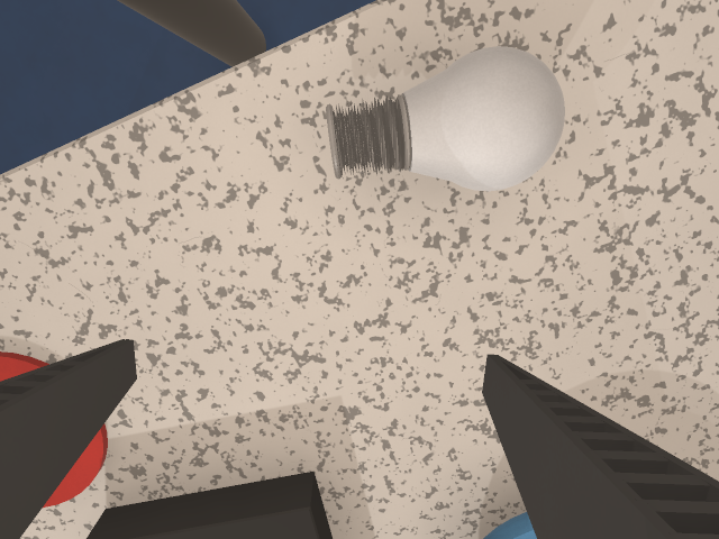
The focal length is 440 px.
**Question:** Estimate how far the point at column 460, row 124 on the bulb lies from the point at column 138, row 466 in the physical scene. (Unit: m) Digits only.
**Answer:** 0.216

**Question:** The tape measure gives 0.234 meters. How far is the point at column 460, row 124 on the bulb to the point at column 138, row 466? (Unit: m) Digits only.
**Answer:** 0.234

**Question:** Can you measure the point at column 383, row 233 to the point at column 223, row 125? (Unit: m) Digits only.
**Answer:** 0.083

